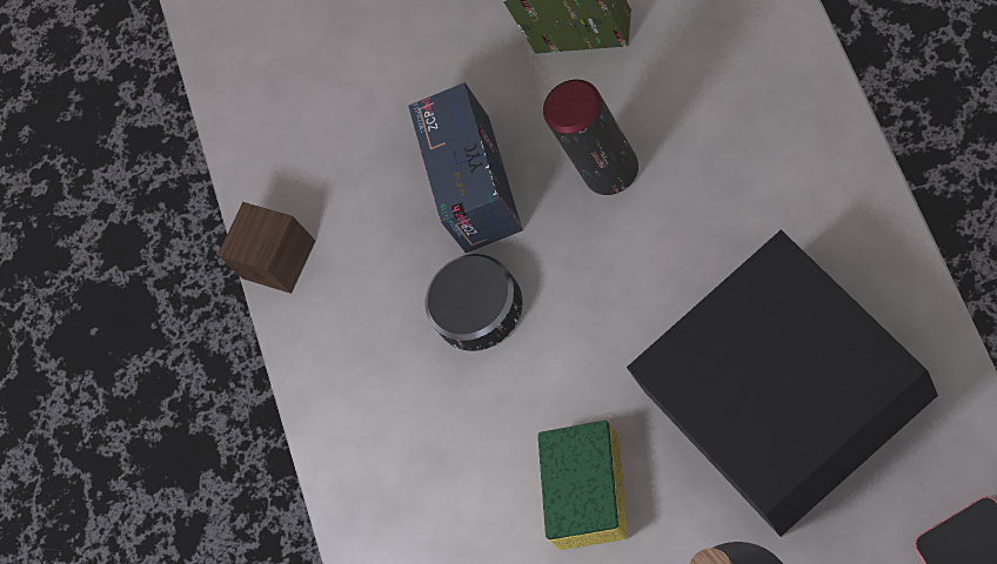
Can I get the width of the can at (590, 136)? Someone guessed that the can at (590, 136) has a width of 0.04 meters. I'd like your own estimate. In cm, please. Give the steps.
Distance ≈ 200.5 cm
Opposite edges: (567, 152), (615, 121)
Size in the image = √((615 - 567)² + (152 - 121)²) = 57 px
Focal length ≈ 2270 px
Actual size = distance · size in the image / focal length = 200.5 · 57 / 2270 = 5.0 cm
